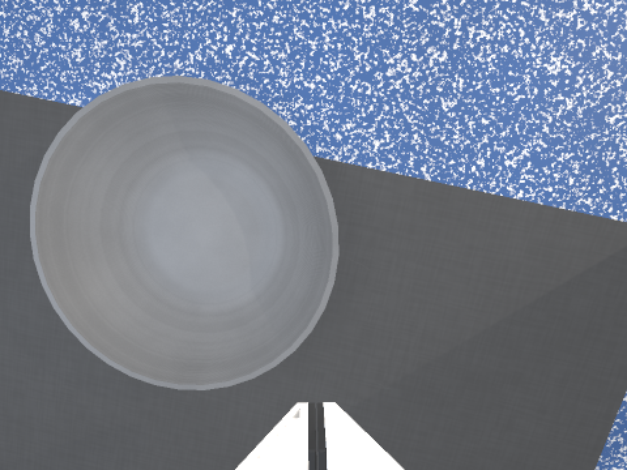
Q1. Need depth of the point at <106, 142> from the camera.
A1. Roughly 184 millimeters.

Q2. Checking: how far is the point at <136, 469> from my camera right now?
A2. Roughly 242 millimeters.

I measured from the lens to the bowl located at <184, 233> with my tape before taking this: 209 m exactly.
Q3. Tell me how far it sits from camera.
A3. 209 m can't be right. It looks like about 209 millimeters.

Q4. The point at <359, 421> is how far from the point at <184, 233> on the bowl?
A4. Roughly 160 millimeters.

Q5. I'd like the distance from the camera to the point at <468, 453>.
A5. Roughly 225 millimeters.

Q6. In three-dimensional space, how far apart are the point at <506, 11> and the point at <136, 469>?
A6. Roughly 358 millimeters.

